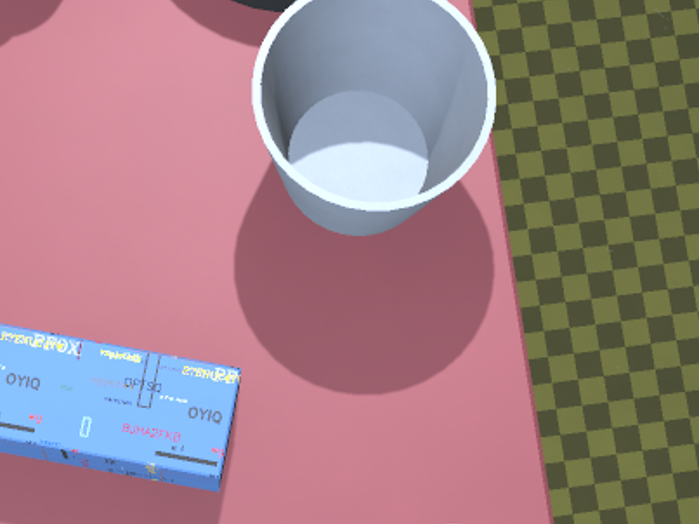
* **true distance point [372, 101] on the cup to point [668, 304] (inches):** 30.6
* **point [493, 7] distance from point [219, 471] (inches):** 35.6
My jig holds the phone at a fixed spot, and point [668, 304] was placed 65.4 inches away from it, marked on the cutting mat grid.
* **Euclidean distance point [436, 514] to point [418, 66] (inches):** 6.6
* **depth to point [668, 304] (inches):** 65.4
